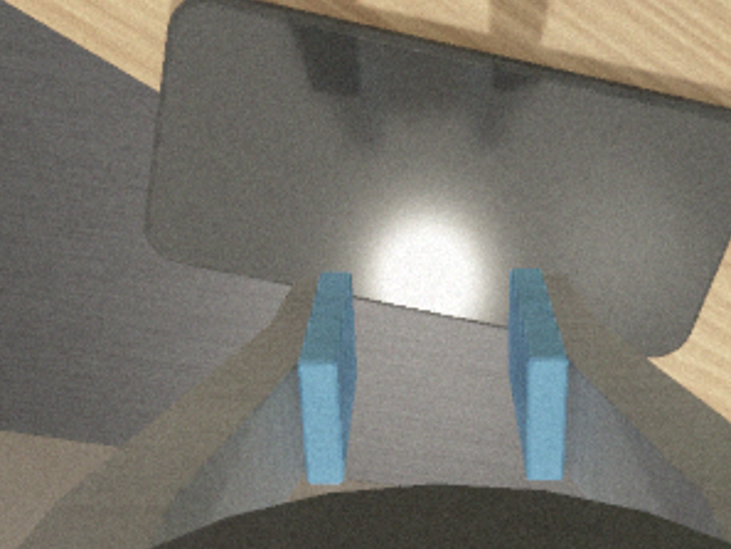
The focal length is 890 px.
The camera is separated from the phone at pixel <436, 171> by 8 inches.
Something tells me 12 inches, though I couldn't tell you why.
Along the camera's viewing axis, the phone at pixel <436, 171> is 8 inches out.
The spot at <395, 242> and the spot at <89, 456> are 21 inches apart.
